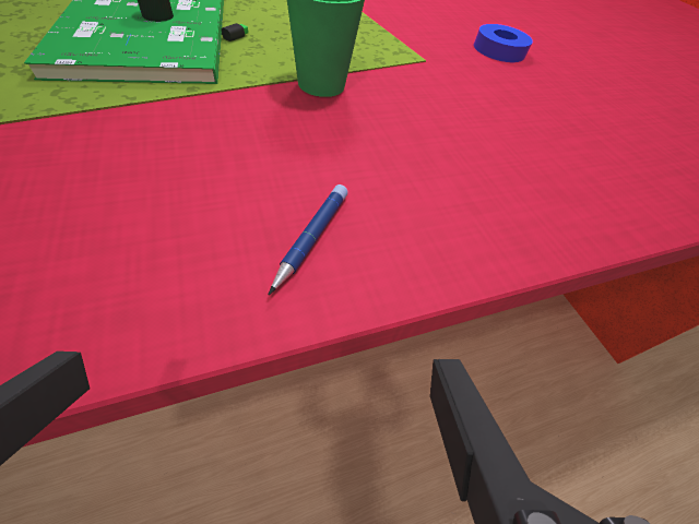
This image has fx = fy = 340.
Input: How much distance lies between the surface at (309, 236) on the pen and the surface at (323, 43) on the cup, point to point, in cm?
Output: 18.7 cm.
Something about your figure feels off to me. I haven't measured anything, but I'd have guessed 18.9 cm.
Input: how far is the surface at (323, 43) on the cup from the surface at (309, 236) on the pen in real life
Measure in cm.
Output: 18.7 cm.
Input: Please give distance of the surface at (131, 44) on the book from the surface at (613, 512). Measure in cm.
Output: 125.6 cm.
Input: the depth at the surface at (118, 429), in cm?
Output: 79.9 cm.
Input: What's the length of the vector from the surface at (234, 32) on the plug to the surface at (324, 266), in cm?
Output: 32.6 cm.
